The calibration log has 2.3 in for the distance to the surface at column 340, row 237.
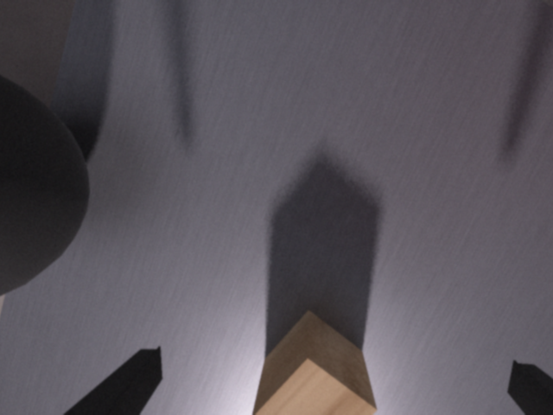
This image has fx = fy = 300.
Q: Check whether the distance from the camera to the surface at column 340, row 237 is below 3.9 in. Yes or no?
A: Yes
